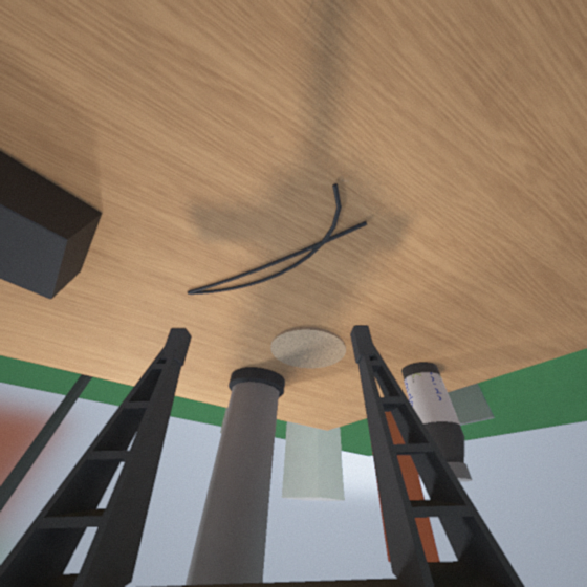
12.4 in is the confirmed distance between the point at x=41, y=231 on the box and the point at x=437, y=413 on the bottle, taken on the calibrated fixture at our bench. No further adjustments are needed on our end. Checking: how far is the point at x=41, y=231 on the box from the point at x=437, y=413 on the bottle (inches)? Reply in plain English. The straight-line distance between the point at x=41, y=231 on the box and the point at x=437, y=413 on the bottle is 12.4 in.
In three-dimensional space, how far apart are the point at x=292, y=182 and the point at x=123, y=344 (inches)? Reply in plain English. Taking depth into account, the point at x=292, y=182 and the point at x=123, y=344 are 10.5 in apart.
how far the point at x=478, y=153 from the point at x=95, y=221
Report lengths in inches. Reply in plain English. The 3D distance between the point at x=478, y=153 and the point at x=95, y=221 comes to 8.3 in.
